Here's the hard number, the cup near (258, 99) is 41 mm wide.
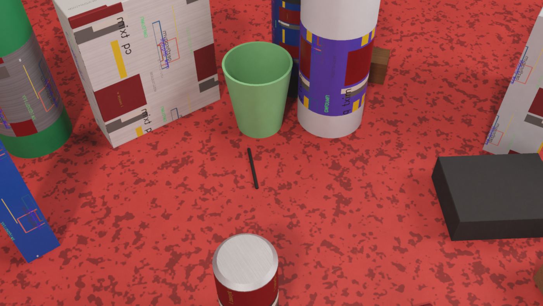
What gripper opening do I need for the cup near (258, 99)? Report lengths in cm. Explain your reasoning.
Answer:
Physical size ≈ 4.1 cm, as given
There's nothing to calculate: the width is 4.1 cm.
